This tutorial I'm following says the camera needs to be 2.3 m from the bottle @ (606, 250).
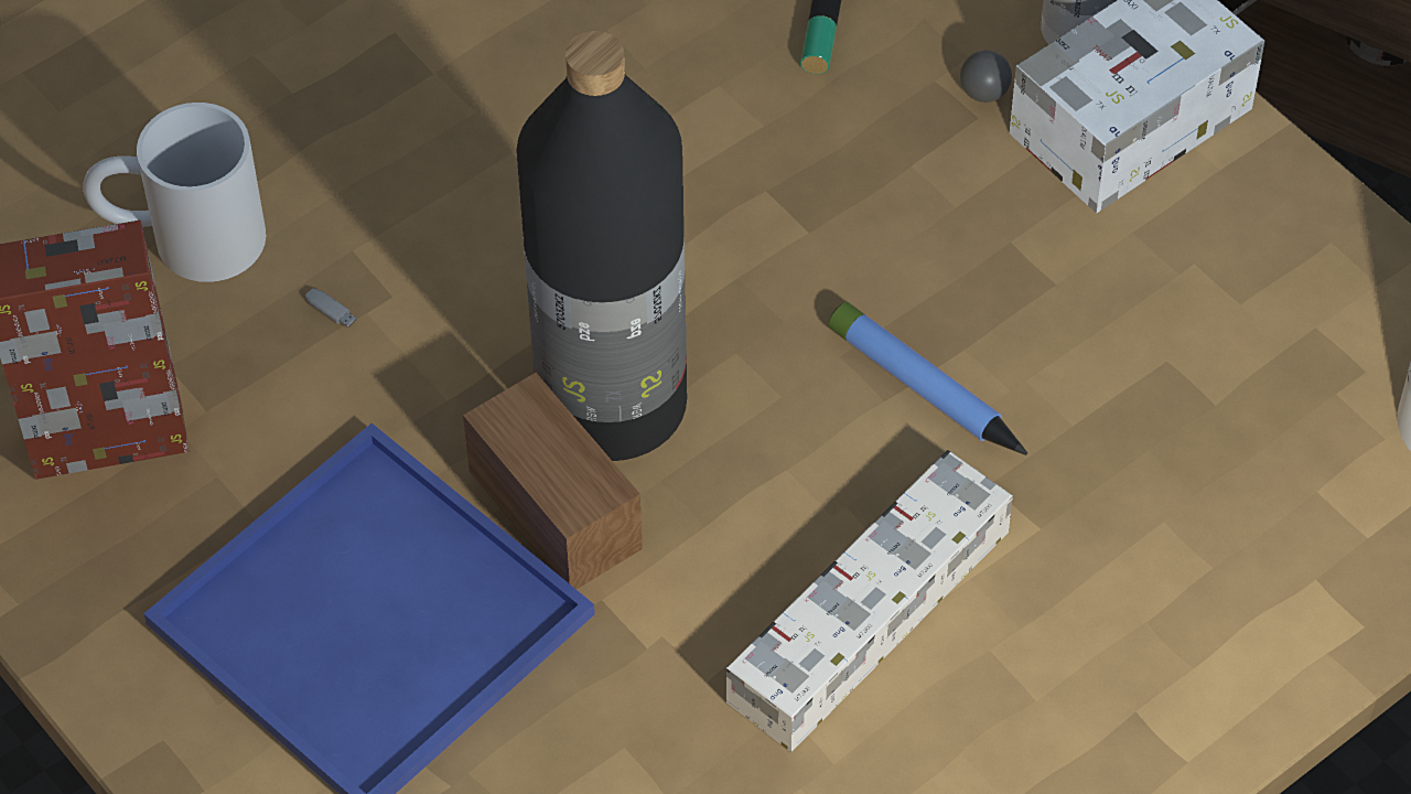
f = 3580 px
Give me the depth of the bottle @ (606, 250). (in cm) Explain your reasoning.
Actual size ≈ 8.6 cm
Endpoints: (524, 249), (683, 242)
Size in the image = √((683 − 524)² + (249 − 242)²) = 159 px
Depth = focal length × actual size ÷ size in the image = 3580 × 8.6 ÷ 159 = 193.6 cm
